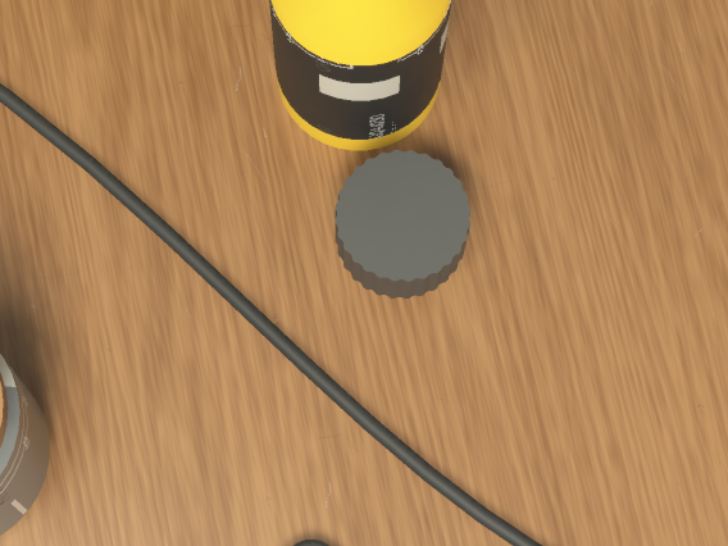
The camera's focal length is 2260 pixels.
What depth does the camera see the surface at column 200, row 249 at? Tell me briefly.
Approximately 850 mm.
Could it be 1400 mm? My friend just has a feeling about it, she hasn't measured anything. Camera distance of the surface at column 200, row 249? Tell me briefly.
It's about 850 mm away.
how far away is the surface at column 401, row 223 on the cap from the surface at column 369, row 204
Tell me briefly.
Close to 14 mm.
